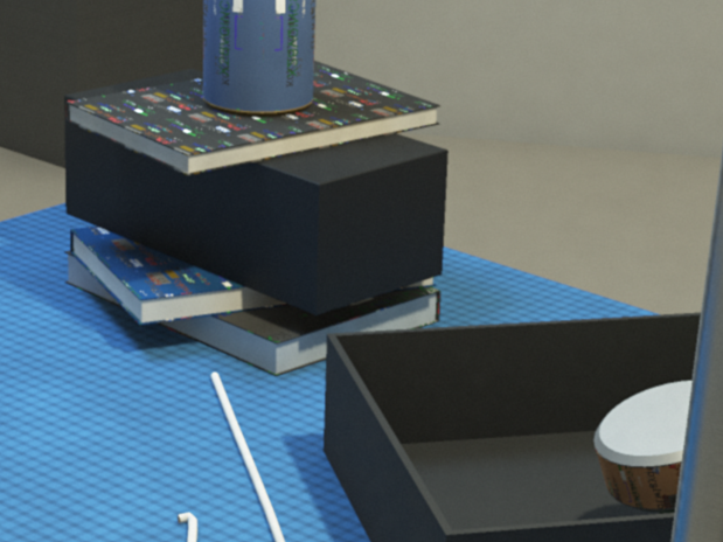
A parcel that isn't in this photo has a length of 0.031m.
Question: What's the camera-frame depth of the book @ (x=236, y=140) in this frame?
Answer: about 1.418m

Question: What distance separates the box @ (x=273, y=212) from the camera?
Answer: about 1.422m

